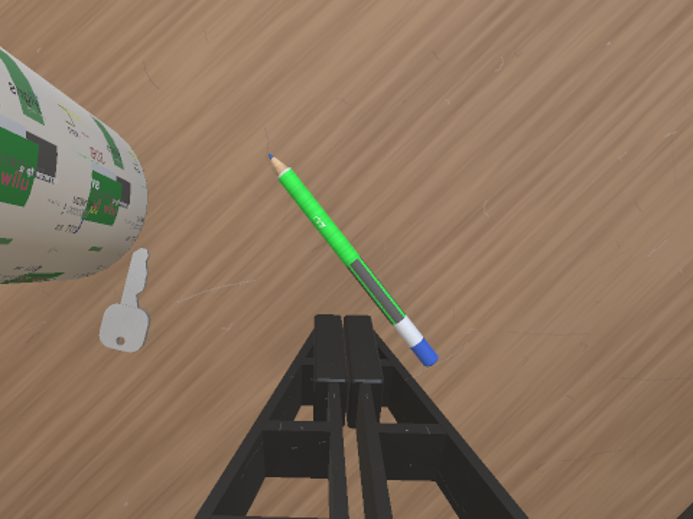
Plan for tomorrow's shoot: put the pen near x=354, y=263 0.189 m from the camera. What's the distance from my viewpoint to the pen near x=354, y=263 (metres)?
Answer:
0.186
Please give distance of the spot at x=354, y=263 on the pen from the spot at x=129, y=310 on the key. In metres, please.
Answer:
0.103
